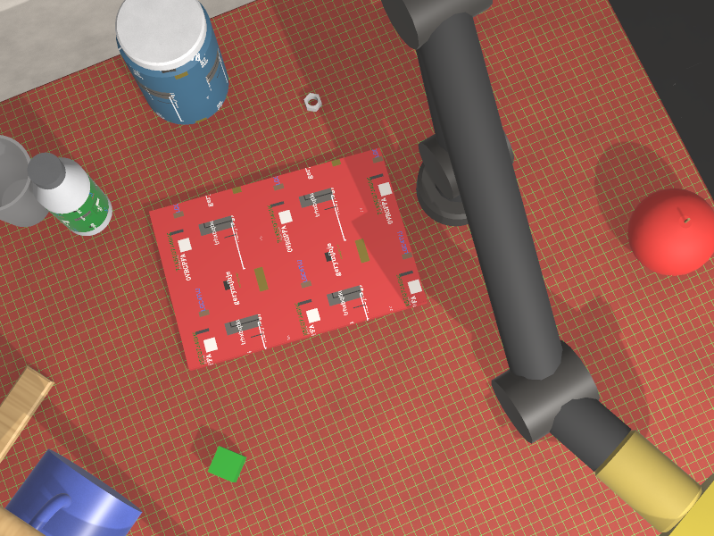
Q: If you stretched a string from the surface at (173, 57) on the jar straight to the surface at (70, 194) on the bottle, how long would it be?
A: about 15 centimeters
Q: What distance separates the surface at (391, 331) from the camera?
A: about 100 centimeters
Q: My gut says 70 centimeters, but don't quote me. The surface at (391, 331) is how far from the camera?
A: about 100 centimeters
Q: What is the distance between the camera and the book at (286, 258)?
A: about 101 centimeters
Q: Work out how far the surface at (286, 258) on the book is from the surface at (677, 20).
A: about 116 centimeters
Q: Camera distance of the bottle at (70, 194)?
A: about 91 centimeters
